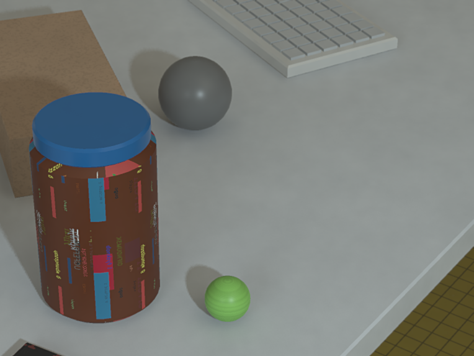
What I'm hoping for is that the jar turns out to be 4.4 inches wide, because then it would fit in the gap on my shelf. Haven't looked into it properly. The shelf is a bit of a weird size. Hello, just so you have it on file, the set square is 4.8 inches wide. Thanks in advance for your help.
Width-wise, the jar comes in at 3.4 inches.
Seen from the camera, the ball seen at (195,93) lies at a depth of 44.4 inches.
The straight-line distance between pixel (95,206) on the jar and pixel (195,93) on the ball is 10.9 inches.
